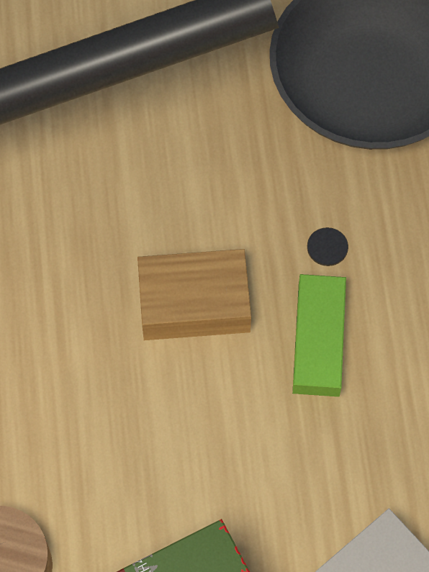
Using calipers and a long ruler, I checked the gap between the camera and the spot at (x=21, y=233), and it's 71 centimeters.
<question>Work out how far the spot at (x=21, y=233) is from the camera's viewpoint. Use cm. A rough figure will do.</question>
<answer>71 centimeters.</answer>
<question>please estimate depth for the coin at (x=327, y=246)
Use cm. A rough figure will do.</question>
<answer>71 centimeters.</answer>
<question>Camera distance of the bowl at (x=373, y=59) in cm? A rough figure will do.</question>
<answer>74 centimeters.</answer>
